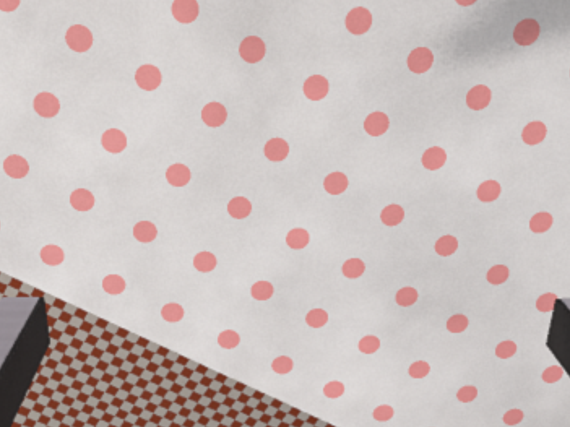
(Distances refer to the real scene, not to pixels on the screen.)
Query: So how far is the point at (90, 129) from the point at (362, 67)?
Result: about 3.5 inches
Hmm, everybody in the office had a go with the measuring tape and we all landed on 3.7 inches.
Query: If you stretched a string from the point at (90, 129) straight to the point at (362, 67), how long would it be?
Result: 3.7 inches
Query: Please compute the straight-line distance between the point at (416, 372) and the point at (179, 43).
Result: about 6.4 inches
